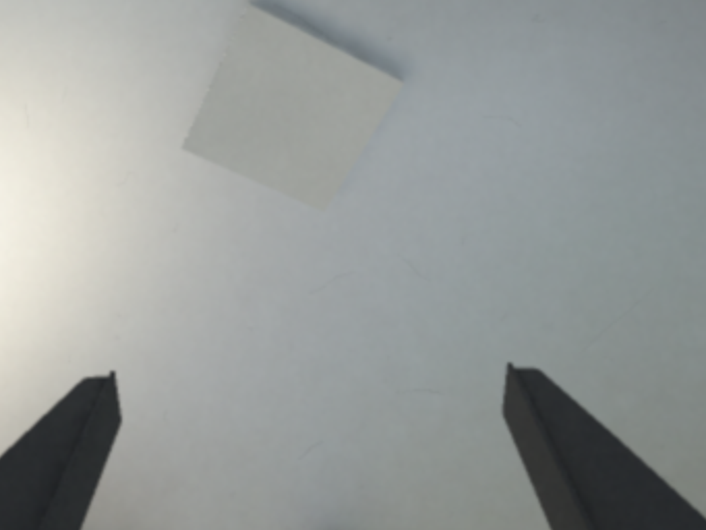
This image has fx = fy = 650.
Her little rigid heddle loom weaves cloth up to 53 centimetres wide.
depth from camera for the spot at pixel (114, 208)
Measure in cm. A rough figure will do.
20 centimetres
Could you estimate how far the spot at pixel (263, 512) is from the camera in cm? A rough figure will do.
30 centimetres
